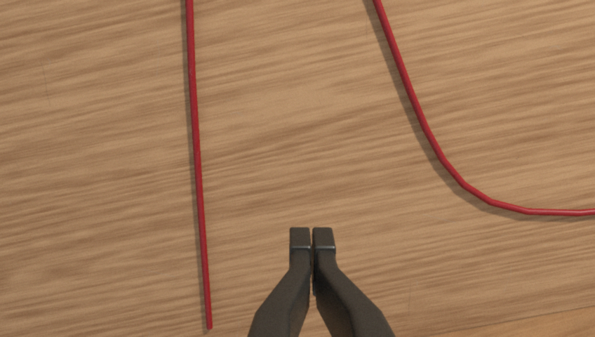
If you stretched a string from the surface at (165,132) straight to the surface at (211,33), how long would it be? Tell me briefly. Roughly 5.4 centimetres in a straight line.
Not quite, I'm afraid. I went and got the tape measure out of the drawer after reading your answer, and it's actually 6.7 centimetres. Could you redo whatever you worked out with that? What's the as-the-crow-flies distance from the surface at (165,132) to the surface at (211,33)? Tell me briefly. Using the given value, 6.7 centimetres.
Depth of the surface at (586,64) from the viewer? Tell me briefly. The camera is 27.6 centimetres from the surface at (586,64).
